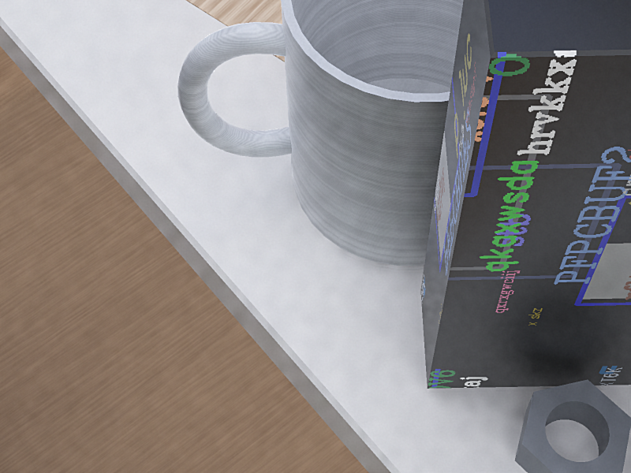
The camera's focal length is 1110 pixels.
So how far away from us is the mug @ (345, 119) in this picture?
Approximately 34cm.
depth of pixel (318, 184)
It's roughly 38cm from the lens.
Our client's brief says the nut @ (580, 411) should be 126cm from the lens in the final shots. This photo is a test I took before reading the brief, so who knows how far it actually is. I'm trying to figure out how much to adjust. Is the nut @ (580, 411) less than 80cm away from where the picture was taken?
yes
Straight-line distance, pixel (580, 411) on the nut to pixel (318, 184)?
They're about 12cm apart.
